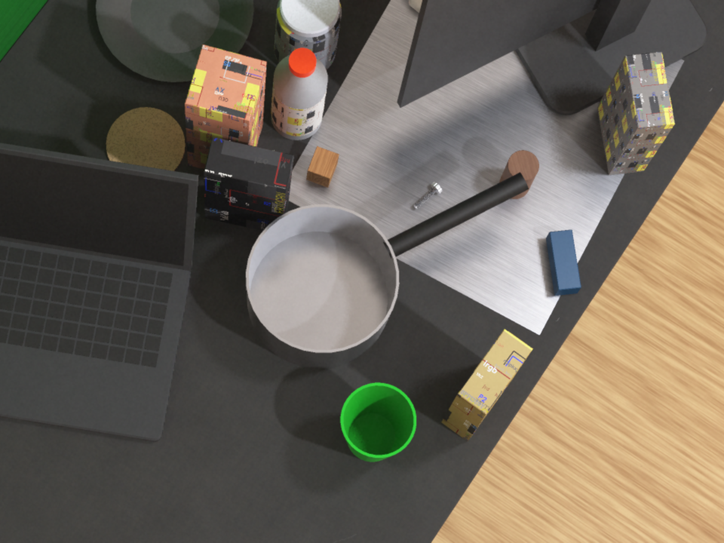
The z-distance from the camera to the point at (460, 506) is 3.17 metres.
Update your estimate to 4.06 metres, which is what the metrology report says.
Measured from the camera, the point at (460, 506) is 4.06 metres away.
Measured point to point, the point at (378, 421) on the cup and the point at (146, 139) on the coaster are 0.55 metres apart.
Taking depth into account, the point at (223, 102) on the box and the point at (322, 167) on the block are 0.27 metres apart.
